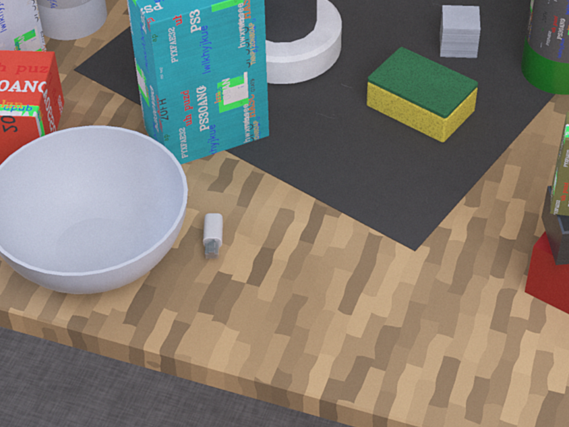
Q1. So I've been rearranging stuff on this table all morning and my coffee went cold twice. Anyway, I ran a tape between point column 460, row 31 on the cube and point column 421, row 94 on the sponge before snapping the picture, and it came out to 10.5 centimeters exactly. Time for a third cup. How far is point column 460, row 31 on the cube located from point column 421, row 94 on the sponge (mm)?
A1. 105 mm

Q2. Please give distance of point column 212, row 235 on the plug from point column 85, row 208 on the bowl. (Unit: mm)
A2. approx. 122 mm

